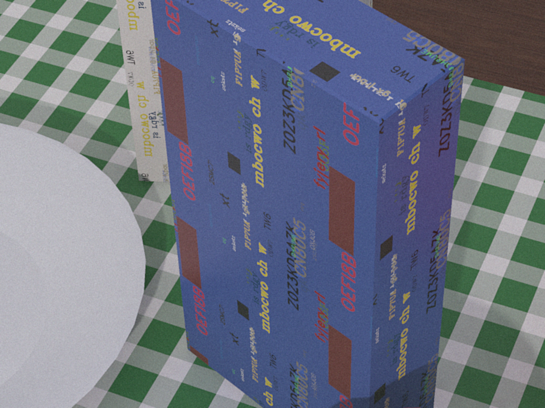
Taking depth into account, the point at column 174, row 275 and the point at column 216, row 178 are 126 millimeters apart.
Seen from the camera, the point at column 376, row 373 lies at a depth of 479 millimeters.
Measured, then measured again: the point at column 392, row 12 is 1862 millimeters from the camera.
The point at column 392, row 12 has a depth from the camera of 1862 millimeters.
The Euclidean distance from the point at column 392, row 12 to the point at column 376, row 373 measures 1419 millimeters.
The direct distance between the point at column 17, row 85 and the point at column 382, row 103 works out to 317 millimeters.
